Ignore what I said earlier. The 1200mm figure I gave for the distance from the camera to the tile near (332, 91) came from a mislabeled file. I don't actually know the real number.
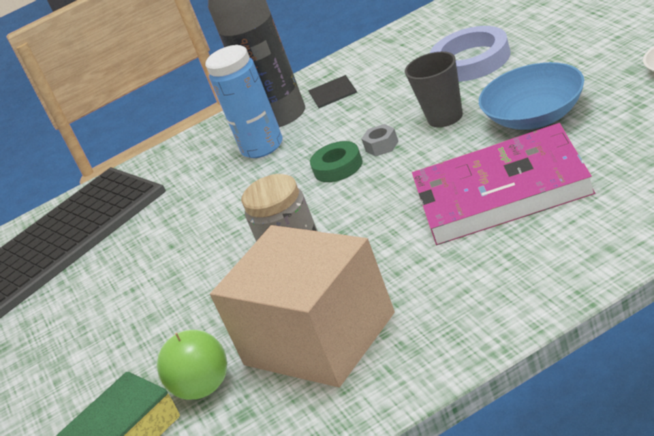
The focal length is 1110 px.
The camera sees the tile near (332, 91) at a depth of 1578mm.
